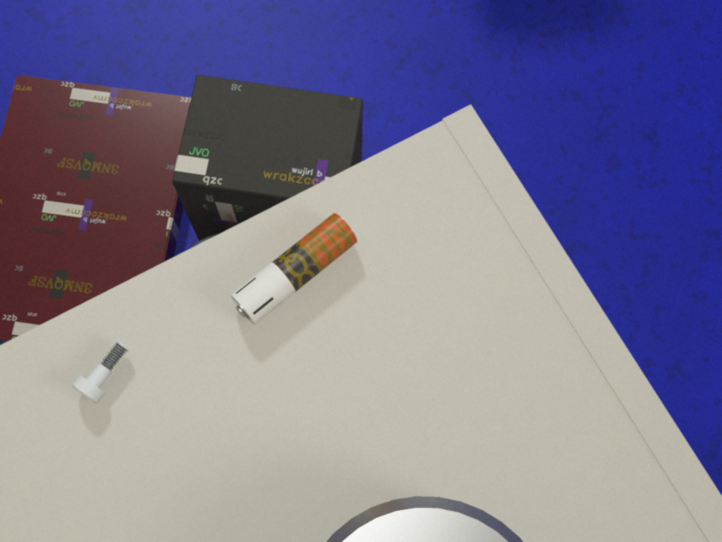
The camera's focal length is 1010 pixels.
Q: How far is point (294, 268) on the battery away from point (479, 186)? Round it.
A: approx. 8 centimetres
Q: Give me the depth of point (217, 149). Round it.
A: approx. 55 centimetres
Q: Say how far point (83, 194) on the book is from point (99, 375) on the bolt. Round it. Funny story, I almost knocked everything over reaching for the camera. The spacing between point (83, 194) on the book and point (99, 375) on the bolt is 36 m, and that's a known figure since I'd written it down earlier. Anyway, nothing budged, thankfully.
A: About 36 centimetres, going by the photo. Is 36 m a typo?
